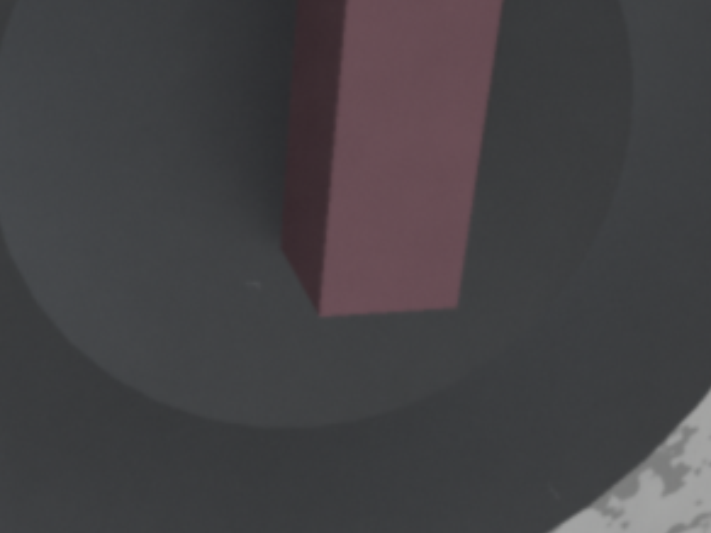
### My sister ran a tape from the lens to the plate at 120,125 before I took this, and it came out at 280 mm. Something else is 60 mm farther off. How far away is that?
340 mm.

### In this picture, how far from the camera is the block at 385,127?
Around 257 mm.

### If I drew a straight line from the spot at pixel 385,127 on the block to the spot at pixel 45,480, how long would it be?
Around 133 mm.

